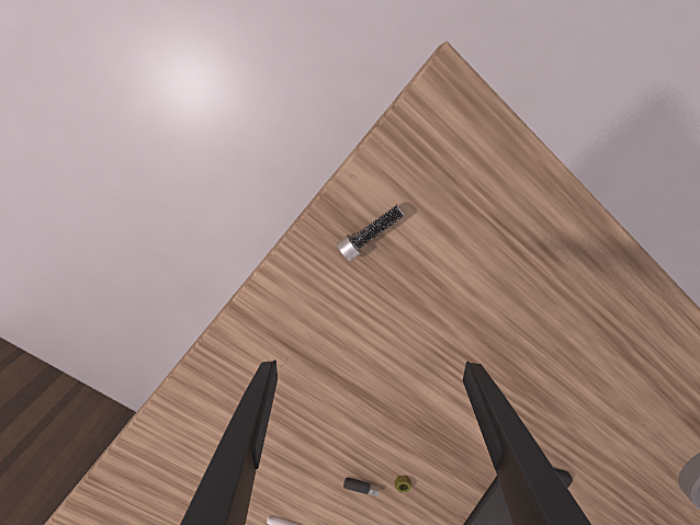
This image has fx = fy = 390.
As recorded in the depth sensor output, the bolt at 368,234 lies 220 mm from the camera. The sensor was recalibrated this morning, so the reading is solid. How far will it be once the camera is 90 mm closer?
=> 130 mm.
